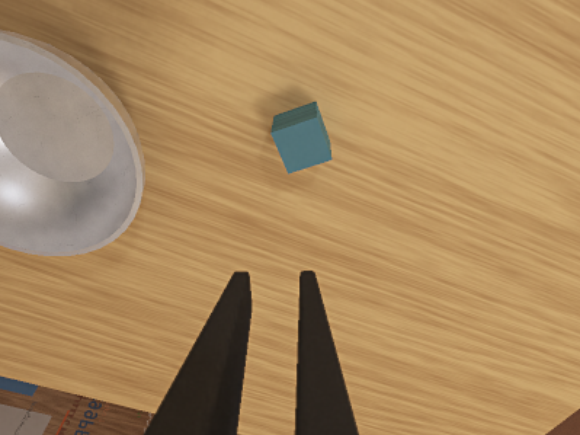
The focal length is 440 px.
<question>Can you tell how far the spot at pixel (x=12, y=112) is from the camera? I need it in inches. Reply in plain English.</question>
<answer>About 9.6 inches.</answer>
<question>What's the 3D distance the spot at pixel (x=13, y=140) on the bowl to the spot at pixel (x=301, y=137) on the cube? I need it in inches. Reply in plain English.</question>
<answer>It comes to 6.4 inches.</answer>
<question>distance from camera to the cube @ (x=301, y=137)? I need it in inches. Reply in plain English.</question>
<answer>The cube @ (x=301, y=137) sits about 8.7 inches away.</answer>
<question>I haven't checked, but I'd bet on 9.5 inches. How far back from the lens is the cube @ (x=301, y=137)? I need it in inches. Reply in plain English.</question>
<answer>8.7 inches from the camera.</answer>
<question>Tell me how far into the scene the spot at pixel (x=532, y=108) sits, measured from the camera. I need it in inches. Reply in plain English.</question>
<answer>Approximately 9.2 inches.</answer>
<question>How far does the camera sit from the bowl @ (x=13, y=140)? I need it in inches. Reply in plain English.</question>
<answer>Looks like 9.9 inches.</answer>
